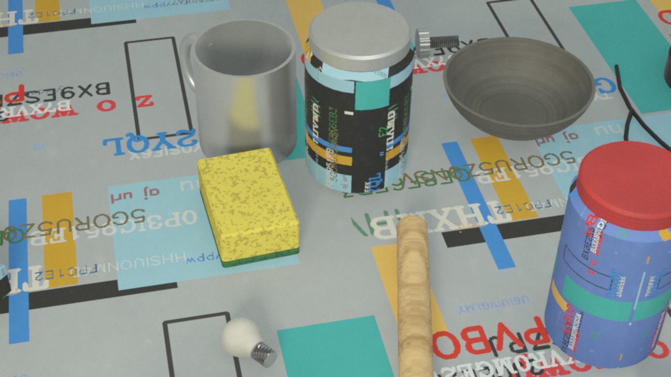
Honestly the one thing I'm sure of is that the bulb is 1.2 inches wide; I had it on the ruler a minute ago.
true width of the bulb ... 1.2 inches
